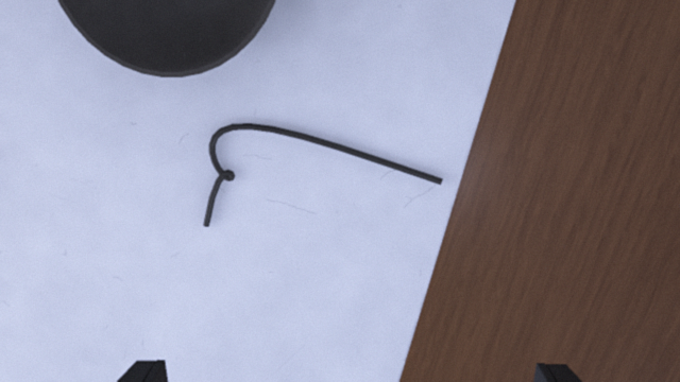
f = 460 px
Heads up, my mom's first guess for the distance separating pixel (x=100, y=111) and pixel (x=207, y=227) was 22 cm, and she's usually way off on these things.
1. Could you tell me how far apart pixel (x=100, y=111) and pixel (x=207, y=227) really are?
About 11 cm.
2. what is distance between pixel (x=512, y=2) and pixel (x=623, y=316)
About 134 cm.
